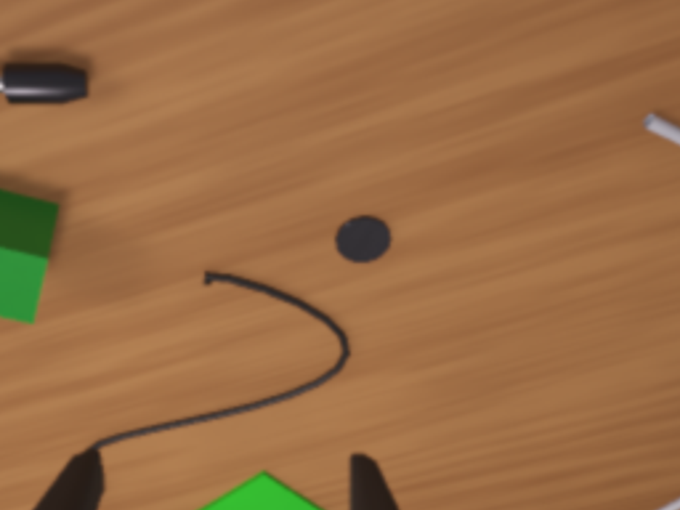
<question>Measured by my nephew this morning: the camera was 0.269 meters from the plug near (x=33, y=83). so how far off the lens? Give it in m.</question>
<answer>0.269 meters</answer>
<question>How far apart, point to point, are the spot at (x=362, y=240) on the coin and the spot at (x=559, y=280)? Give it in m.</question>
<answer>Approximately 0.074 meters</answer>
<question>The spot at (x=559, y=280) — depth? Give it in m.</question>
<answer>Approximately 0.343 meters</answer>
